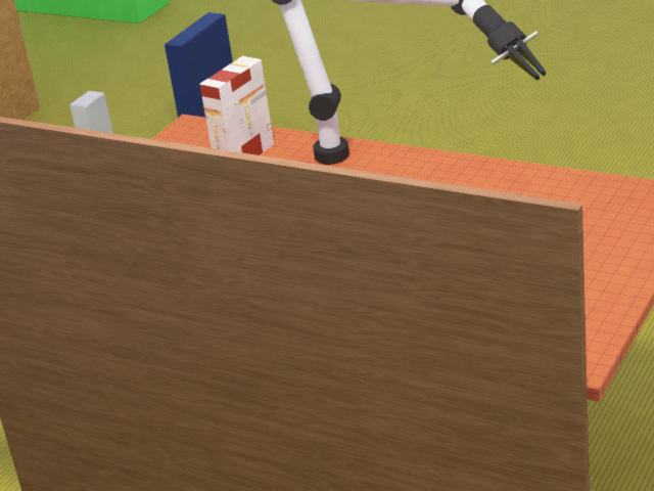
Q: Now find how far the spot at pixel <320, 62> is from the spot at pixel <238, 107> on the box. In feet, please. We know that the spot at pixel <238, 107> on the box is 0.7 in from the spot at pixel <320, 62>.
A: It looks closer to 0.7 ft, so I'd double-check that 0.7 in.
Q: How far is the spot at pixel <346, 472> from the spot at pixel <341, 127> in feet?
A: 7.6 ft.
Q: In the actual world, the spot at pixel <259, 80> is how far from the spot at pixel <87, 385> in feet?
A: 2.7 ft.
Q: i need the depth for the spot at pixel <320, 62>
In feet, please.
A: 10.3 ft.
